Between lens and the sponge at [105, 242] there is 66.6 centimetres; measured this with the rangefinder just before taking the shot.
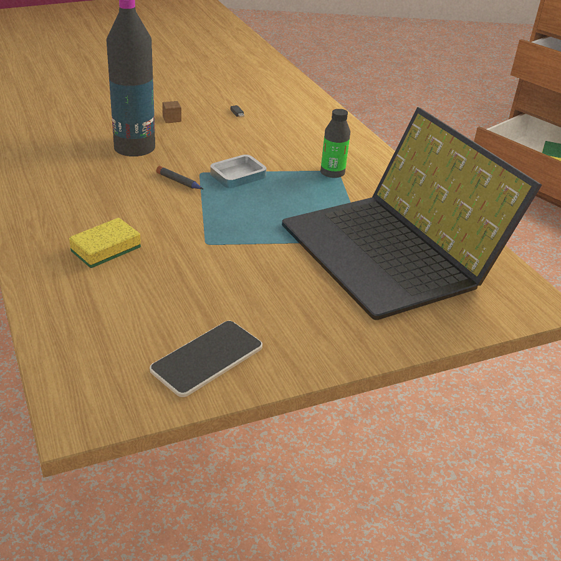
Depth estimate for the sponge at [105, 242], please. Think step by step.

Depth ≈ 66.6 cm (given)
So the depth is 66.6 cm.
